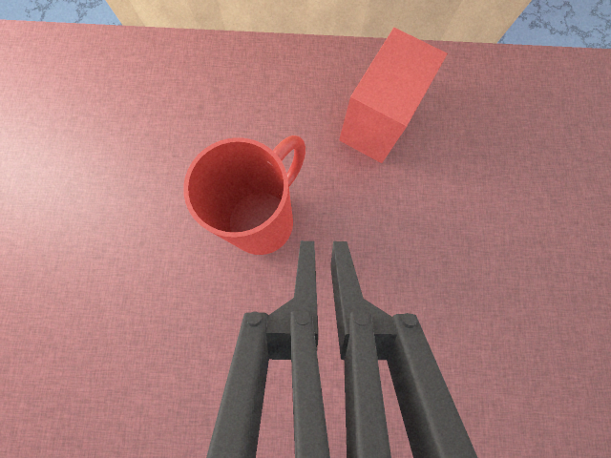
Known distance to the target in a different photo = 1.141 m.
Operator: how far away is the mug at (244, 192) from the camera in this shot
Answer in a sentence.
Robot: I'd say 0.284 m.
